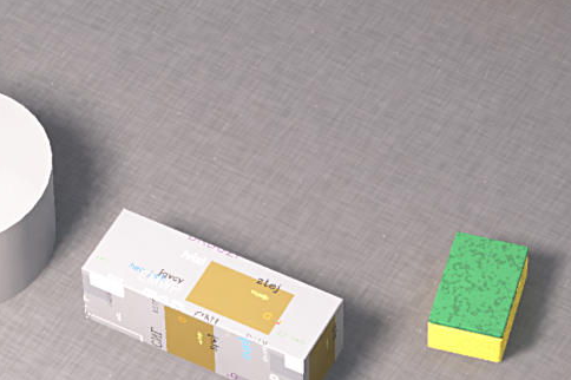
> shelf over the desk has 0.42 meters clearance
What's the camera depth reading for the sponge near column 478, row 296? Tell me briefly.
Roughly 2.77 meters.
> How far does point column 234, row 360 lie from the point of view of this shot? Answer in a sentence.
Point column 234, row 360 sits about 2.74 meters away.
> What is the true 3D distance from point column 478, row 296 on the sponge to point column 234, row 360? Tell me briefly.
About 0.21 meters.
